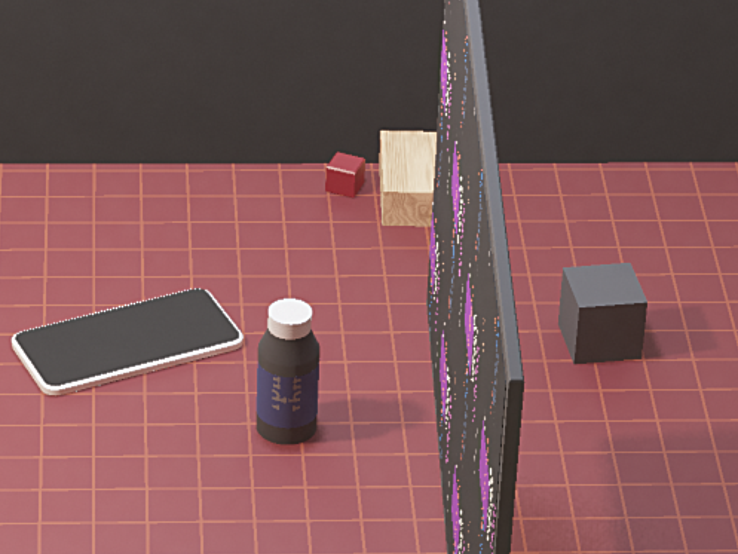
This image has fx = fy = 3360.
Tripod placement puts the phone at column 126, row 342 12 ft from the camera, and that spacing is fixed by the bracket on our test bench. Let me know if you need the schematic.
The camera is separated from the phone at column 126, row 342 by 12 ft.
